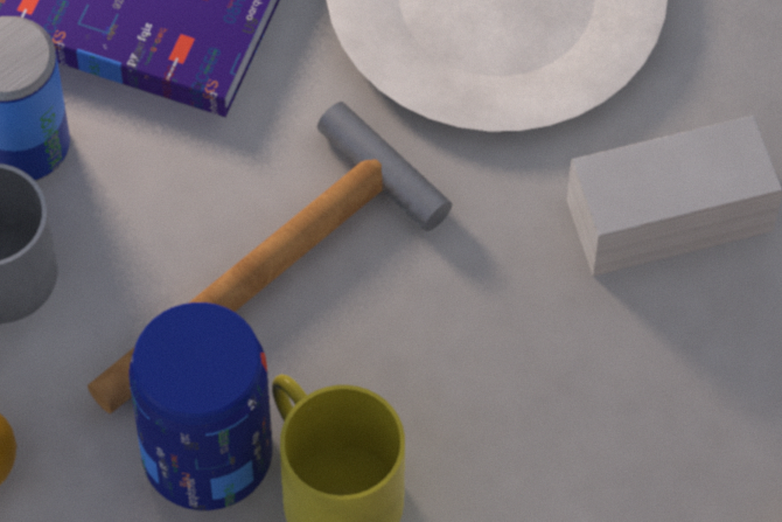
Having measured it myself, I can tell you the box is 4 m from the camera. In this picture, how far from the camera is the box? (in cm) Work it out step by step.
Distance from the camera ≈ 400.0 cm (as stated)
Answer: 400.0 cm
